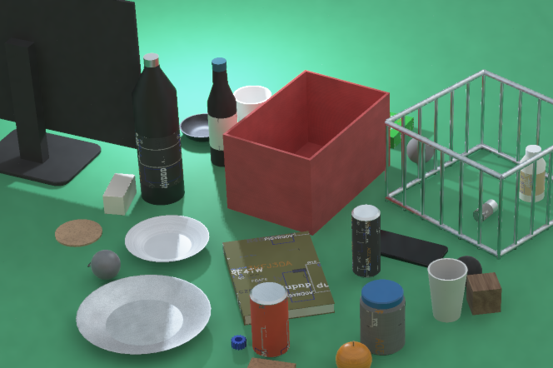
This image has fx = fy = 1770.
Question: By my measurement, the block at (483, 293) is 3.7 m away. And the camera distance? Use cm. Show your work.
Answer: Distance from the camera ≈ 370.0 cm, as given
There's nothing to calculate: the depth is 370.0 cm.
